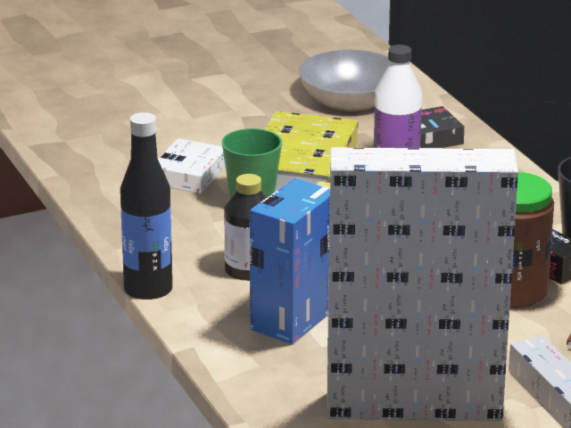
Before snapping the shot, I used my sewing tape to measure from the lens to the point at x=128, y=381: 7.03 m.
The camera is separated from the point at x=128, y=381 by 7.03 m.
